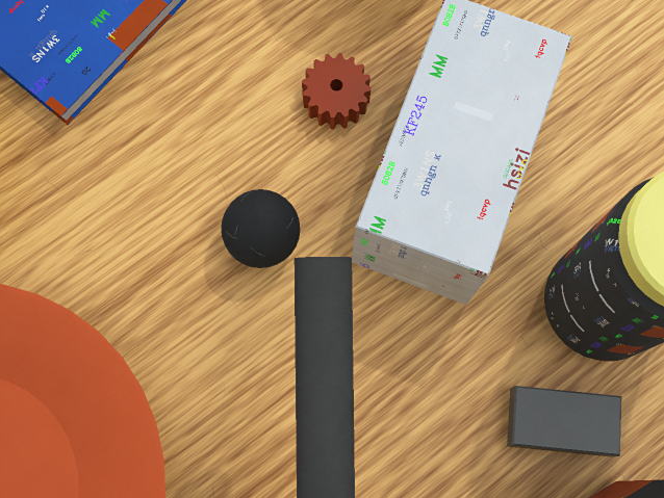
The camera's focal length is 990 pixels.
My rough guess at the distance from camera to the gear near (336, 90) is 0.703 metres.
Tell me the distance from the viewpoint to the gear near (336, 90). ~0.536 metres.
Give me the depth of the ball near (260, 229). ~0.479 metres.
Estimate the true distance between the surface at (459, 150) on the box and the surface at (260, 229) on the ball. ~0.103 metres.
